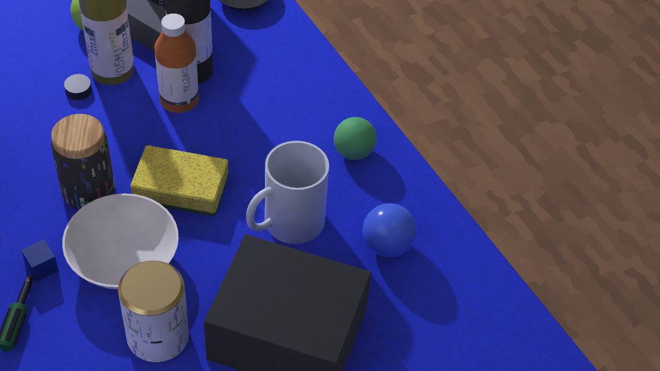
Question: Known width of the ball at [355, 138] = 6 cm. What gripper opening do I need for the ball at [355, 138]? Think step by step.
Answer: True size = 6.0 cm (from the question)
So the width is 6.0 cm.
